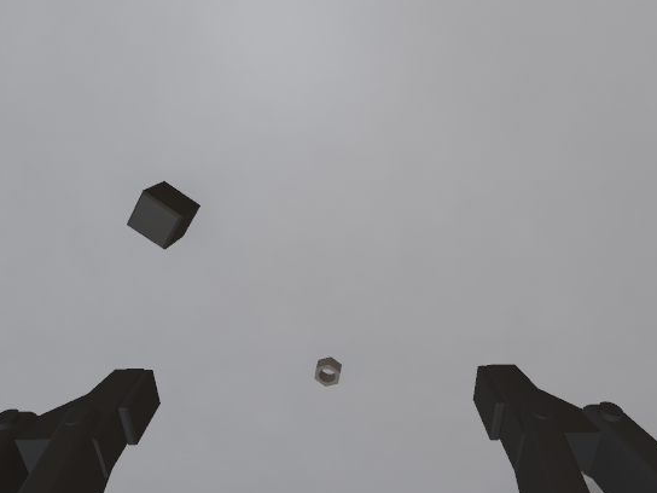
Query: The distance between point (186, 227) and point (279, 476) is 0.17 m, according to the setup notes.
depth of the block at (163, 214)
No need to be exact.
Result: Roughly 0.18 m.
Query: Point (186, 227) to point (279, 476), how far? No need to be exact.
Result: 0.17 m.
